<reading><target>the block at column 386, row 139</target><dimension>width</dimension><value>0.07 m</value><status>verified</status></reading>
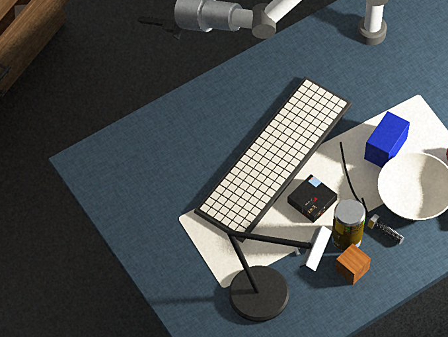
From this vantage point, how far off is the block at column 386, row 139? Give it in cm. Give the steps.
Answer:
Physical size ≈ 7.0 cm (as stated)
Edge pixels: (373, 131), (399, 148)
Size in pixels = √((399 - 373)² + (148 - 131)²) = 31 px
Focal length ≈ 1270 px
Depth = focal length × physical size / size in pixels = 1270 × 7.0 / 31 = 286.8 cm
